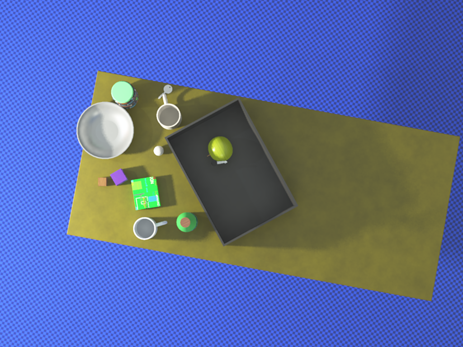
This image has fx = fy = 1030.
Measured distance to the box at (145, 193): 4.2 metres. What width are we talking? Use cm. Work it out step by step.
Distance from the camera = 420.0 cm (from the question)
Opposite edges: (134, 195), (158, 191)
Size in pixels = sqrt((158 - 134)^2 + (195 - 191)^2) = 24 px
Actual size = distance from the camera * size in pixels / focal length = 420.0 * 24 / 1030 = 9.8 cm
